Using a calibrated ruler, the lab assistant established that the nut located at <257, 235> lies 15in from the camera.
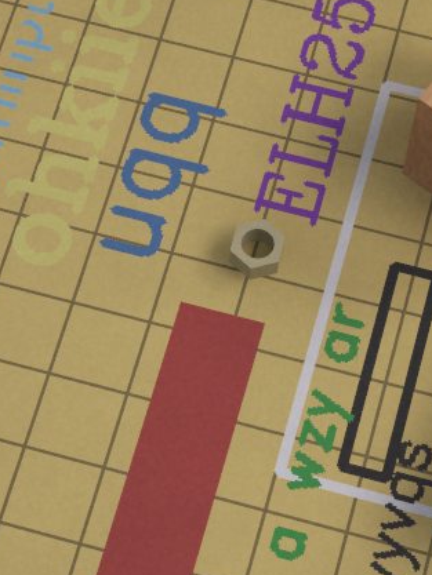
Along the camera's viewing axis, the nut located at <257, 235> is 15in out.
